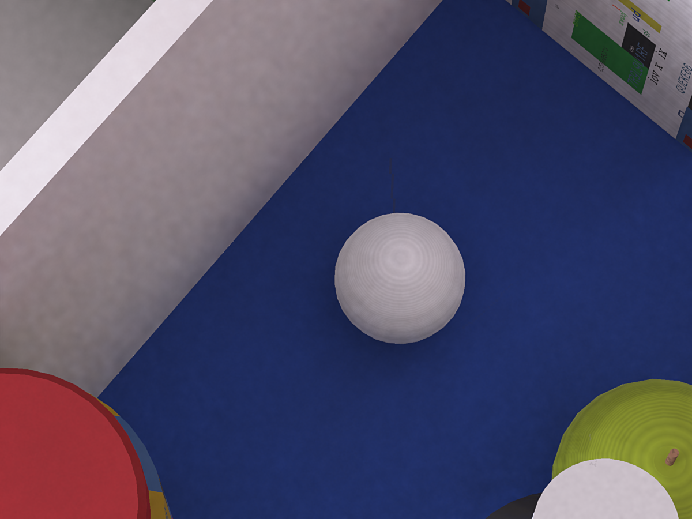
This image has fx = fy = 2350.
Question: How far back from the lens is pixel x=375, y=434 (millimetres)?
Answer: 720 mm

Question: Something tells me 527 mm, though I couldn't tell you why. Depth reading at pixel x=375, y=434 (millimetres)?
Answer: 720 mm

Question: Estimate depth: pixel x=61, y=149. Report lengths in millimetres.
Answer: 568 mm

